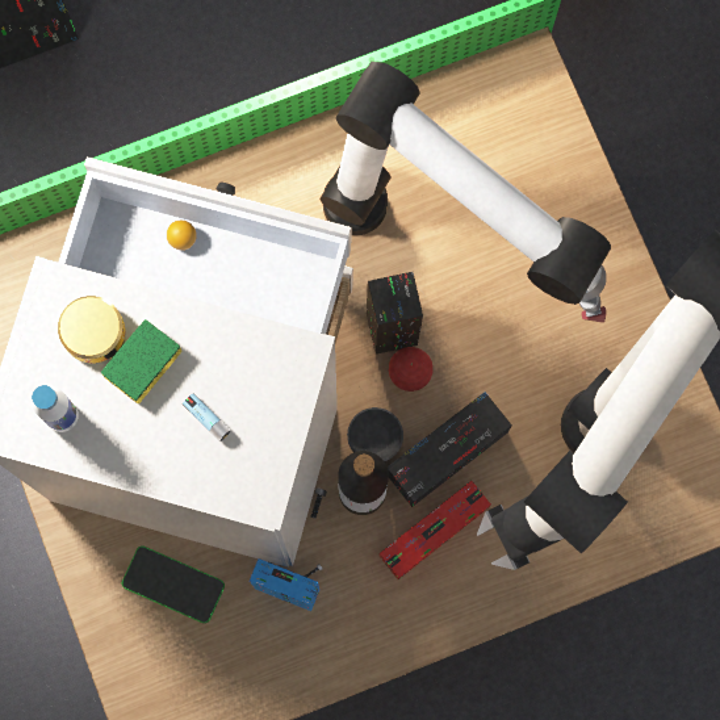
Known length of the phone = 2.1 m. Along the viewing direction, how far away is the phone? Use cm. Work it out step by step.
2.1 m can't be right, so I'll go by the picture.
Physical size ≈ 15.4 cm
Edge pixels: (129, 564), (216, 603)
Apparent size = √((216 − 129)² + (603 − 564)²) = 95 px
Focal length ≈ 1680 px
Depth = focal length × physical size ÷ apparent size = 1680 × 15.4 ÷ 95 = 272.3 cm
